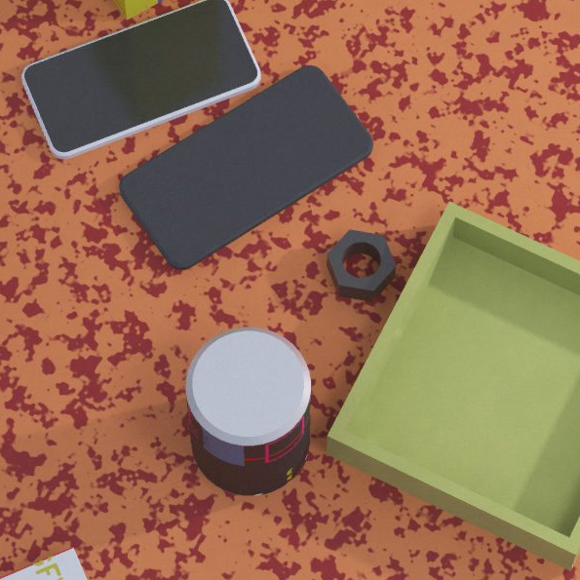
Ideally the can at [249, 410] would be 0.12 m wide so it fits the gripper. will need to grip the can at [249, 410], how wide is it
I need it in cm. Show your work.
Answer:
Distance ≈ 174.1 cm
Edge pixels: (188, 411), (310, 411)
Size in the image = 310 − 188 = 122 px
Focal length ≈ 2960 px
Real size = distance × size in the image ÷ focal length = 174.1 × 122 ÷ 2960 = 7.2 cm
